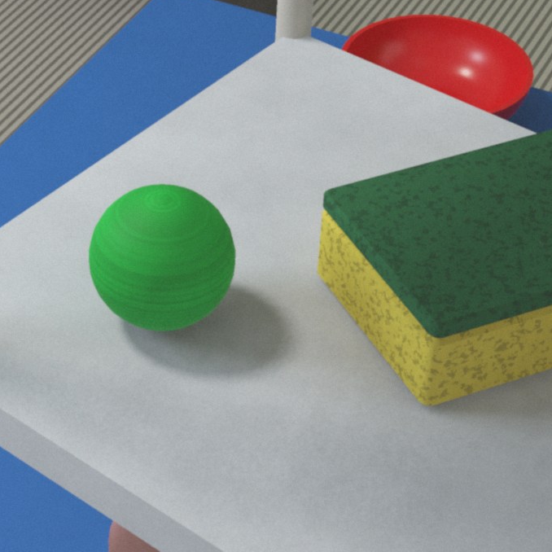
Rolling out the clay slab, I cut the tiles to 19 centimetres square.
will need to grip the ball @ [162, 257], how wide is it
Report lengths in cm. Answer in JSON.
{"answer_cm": 4.2}

